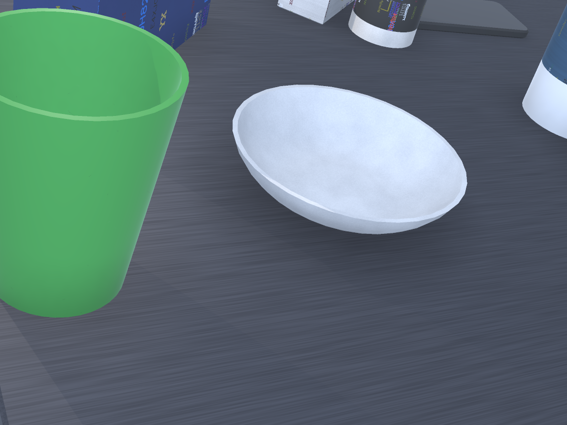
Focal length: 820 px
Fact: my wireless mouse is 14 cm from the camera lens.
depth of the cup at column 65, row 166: 31 cm.
